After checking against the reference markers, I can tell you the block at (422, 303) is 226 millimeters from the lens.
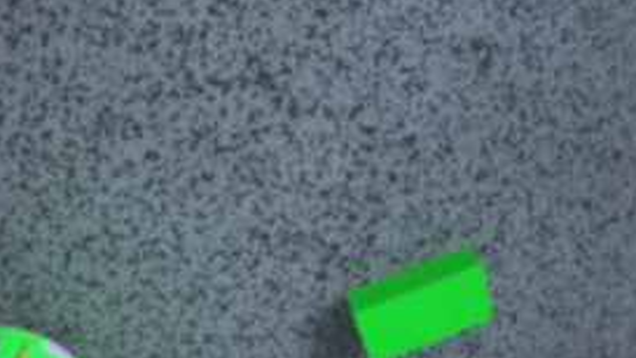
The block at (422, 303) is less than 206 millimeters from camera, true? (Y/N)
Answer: N.
